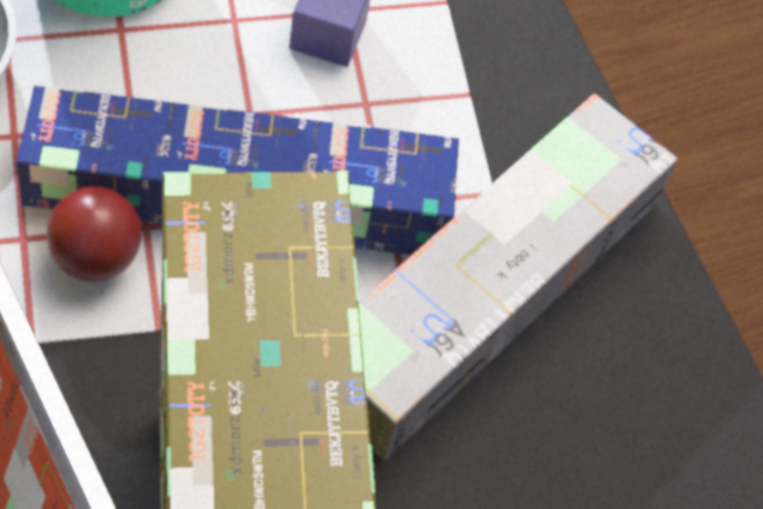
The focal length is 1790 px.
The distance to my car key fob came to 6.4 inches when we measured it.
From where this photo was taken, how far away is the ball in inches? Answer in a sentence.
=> The distance from the camera to the ball is 30.9 inches.
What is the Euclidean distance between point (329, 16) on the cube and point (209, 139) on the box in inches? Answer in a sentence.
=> In the real scene, point (329, 16) on the cube and point (209, 139) on the box are separated by 3.8 inches, point to point.
